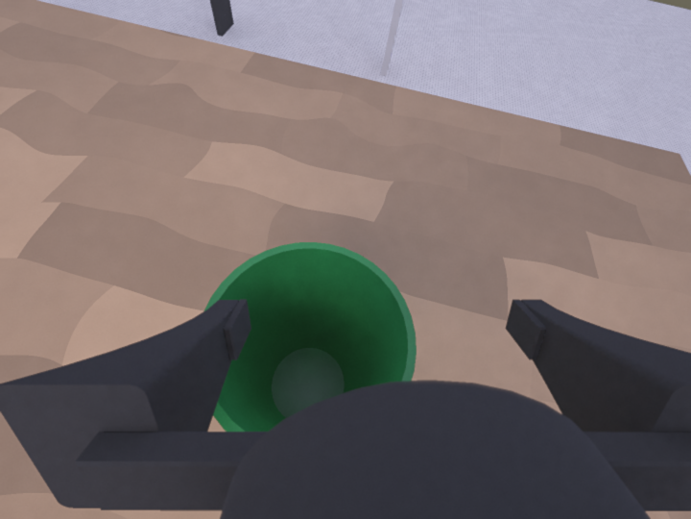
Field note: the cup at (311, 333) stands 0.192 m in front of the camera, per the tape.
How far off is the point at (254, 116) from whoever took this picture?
The camera is 0.331 m from the point at (254, 116).

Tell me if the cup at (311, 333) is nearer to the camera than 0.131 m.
no

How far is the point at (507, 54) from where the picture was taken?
That's 2.292 m.

